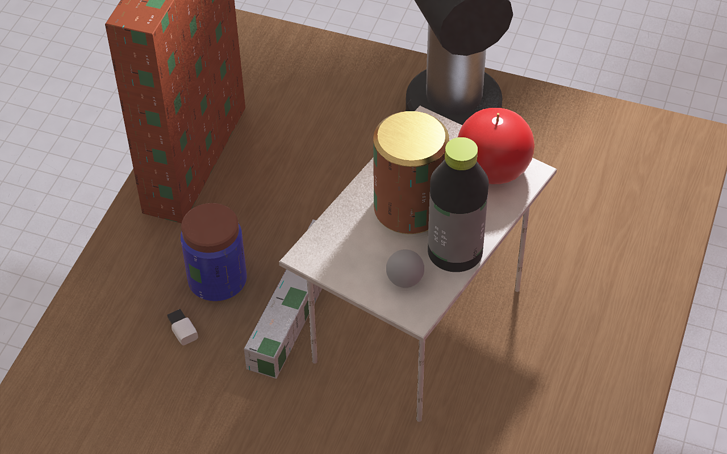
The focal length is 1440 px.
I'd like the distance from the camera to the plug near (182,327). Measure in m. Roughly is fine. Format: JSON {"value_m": 1.6}
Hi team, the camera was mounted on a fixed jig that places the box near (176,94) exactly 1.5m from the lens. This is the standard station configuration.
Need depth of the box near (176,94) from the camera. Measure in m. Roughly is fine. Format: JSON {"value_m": 1.5}
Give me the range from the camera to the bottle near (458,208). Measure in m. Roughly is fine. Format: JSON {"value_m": 1.3}
